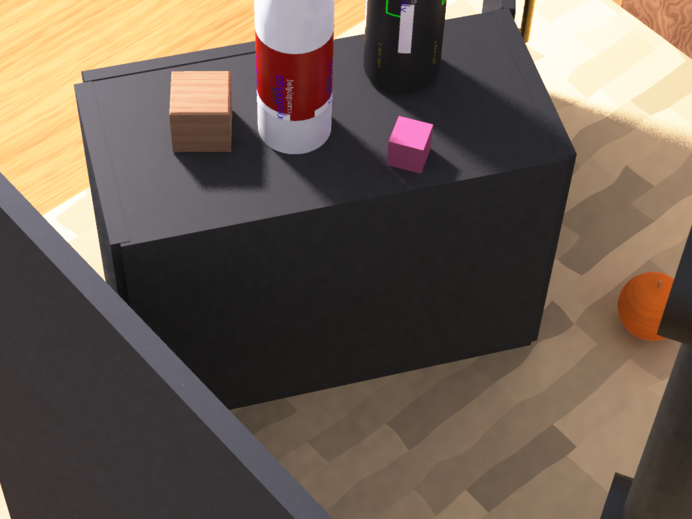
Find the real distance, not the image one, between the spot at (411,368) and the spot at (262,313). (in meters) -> Roughly 0.2 m.
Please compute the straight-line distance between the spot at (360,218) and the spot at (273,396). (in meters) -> I'd say 0.25 m.
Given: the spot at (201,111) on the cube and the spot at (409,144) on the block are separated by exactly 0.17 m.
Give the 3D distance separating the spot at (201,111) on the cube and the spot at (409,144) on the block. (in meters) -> You said it's 0.17 m.
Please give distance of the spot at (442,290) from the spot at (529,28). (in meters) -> 0.37 m
